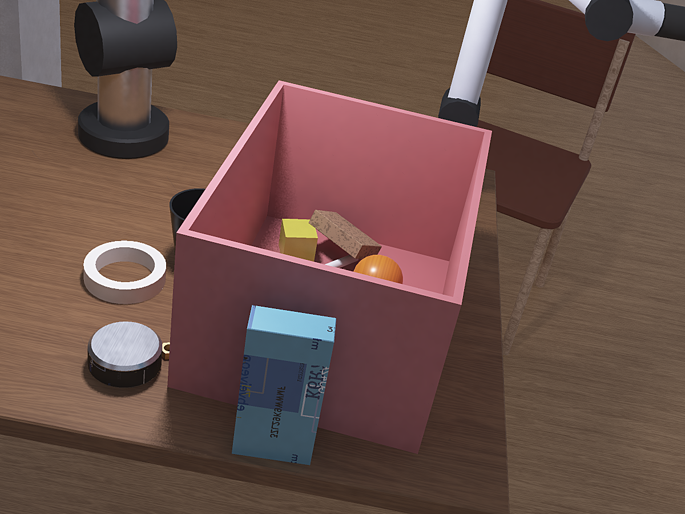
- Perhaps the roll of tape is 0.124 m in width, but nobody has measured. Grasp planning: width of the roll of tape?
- 0.103 m
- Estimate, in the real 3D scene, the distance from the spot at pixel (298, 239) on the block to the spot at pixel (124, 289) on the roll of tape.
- 0.25 m
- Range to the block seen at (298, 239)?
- 1.284 m
